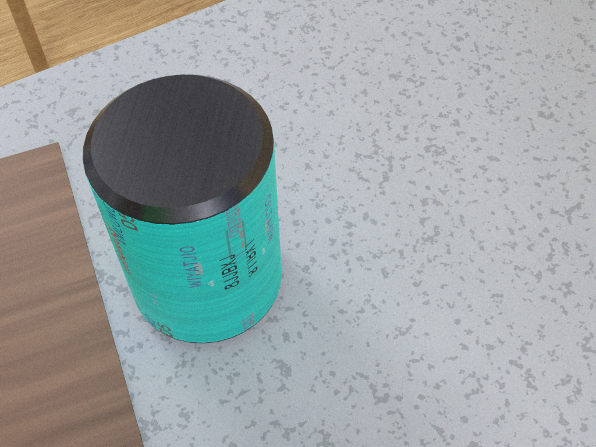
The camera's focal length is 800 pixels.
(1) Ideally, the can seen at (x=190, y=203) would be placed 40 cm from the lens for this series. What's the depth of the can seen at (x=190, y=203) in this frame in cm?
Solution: 29
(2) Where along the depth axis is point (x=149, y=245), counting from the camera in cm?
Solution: 30.6
